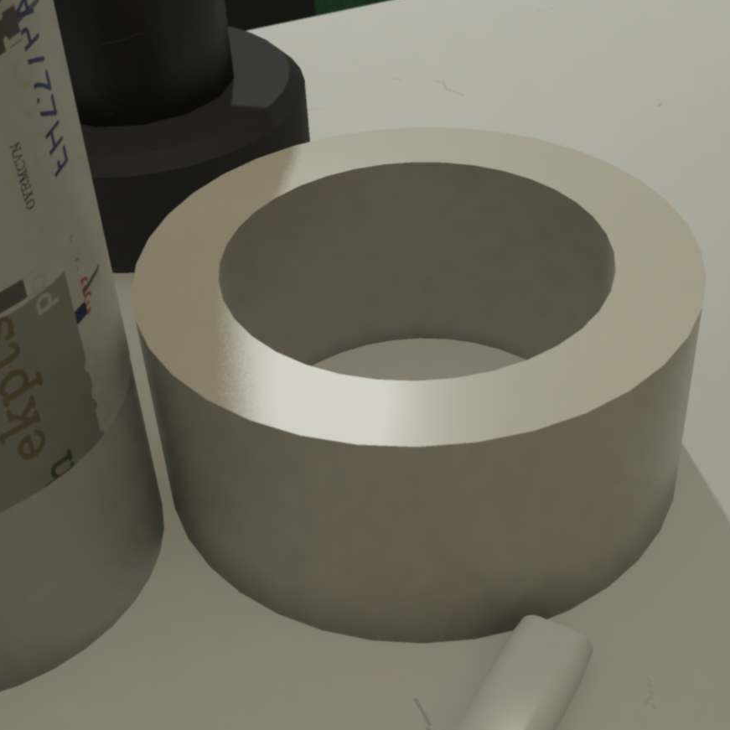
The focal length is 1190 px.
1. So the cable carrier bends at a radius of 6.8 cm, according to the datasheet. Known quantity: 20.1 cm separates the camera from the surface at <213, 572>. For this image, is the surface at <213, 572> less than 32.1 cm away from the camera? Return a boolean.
True
